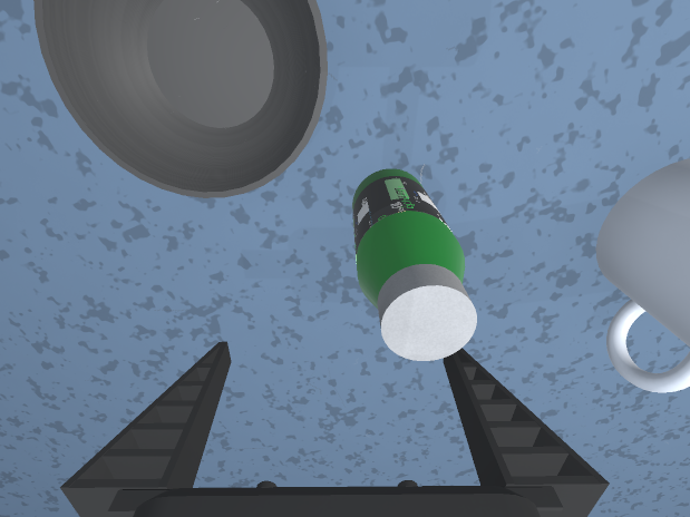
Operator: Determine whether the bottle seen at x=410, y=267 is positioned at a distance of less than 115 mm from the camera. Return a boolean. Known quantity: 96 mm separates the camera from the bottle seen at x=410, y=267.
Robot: True
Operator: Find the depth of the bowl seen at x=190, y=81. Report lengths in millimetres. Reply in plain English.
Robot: That's 143 mm.
